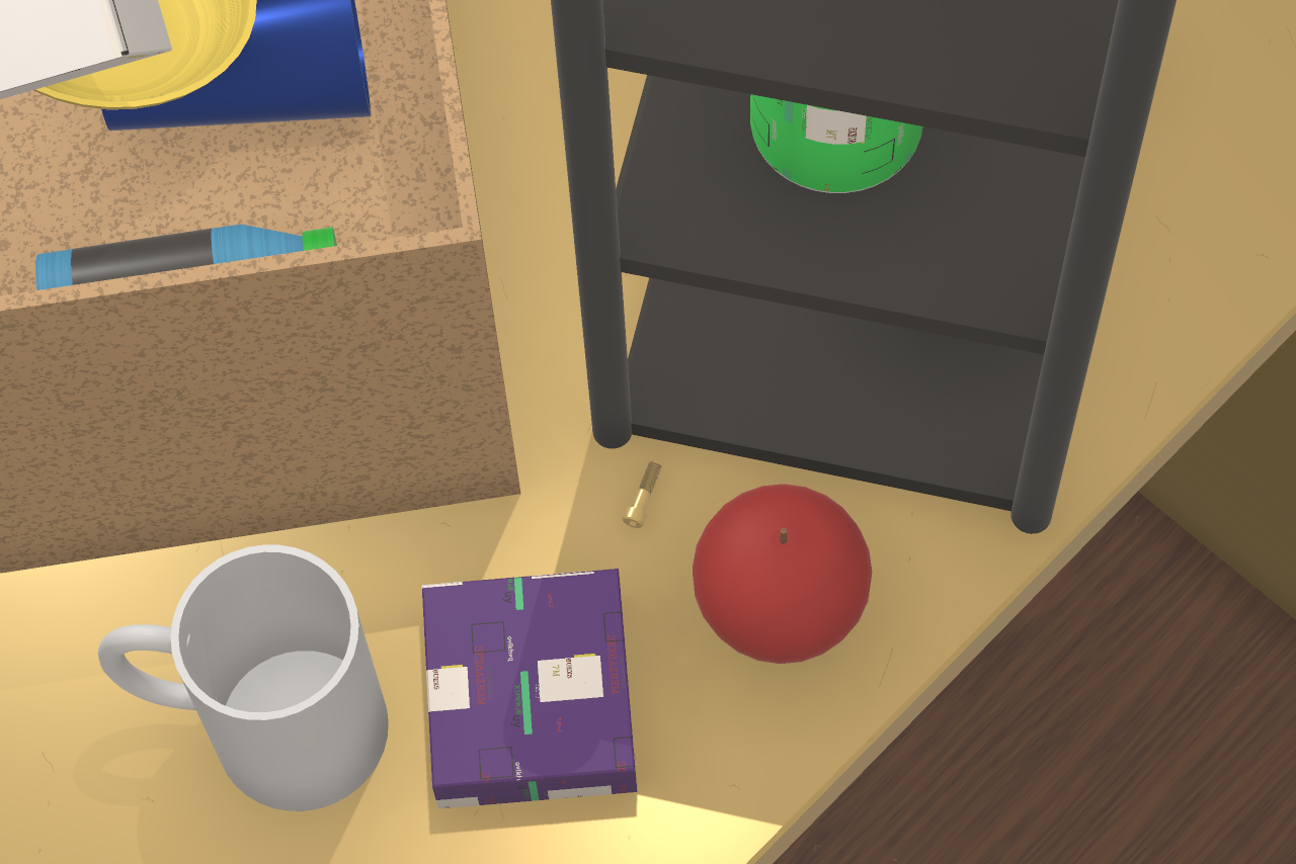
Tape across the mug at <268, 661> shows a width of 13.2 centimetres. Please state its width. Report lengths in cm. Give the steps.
Physical size = 13.2 cm (from the question)
There's nothing to calculate: the width is 13.2 cm.
